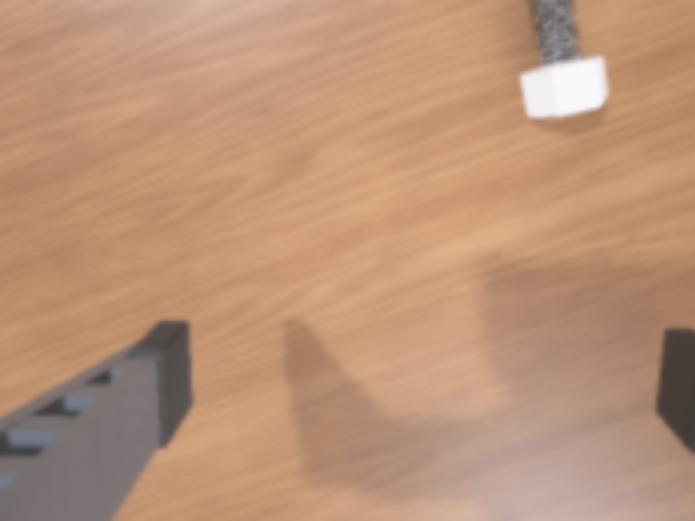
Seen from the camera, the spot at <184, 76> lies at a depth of 0.151 meters.
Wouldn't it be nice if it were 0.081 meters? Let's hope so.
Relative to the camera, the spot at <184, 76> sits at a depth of 0.151 meters.
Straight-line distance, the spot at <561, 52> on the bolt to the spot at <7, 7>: 0.144 meters.
